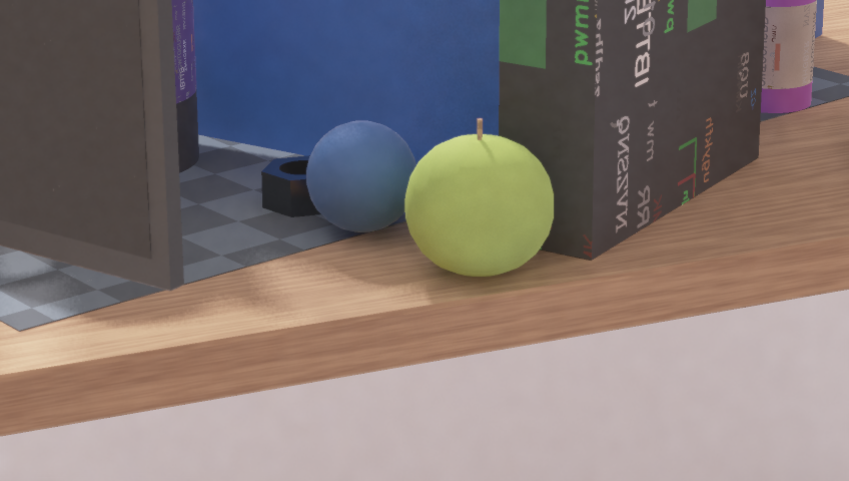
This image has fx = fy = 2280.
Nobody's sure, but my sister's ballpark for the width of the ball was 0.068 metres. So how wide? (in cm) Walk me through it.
Distance ~ 114.5 cm
Edges: (308, 163), (407, 187)
Apparent size = sqrt((407 - 308)**2 + (187 - 163)**2) = 102 px
Physical size = distance * apparent size / focal length = 114.5 * 102 / 2280 = 5.1 cm
